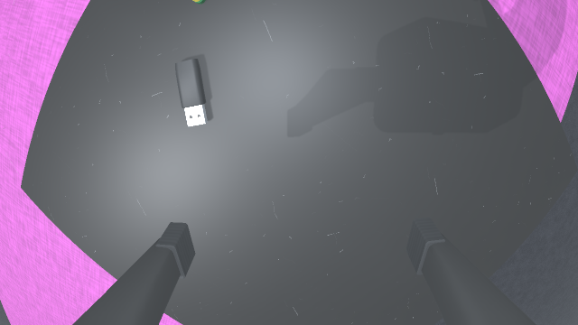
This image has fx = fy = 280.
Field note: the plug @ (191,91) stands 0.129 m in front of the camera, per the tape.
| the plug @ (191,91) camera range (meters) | 0.129 |
